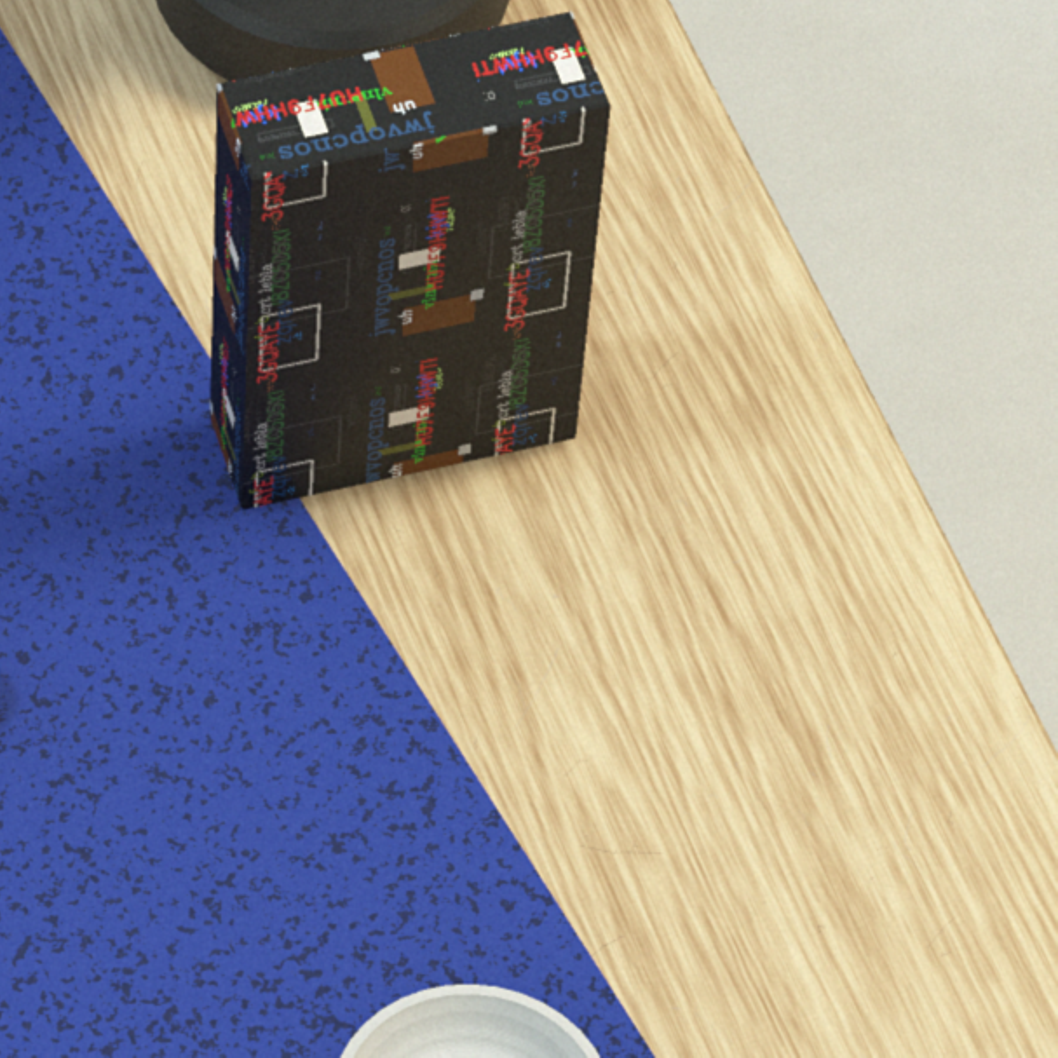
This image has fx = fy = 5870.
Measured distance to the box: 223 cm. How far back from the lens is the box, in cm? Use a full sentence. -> Relative to the camera, the box sits at a depth of 223 cm.
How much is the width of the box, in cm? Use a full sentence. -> The span of the box from edge to edge is 15 cm.
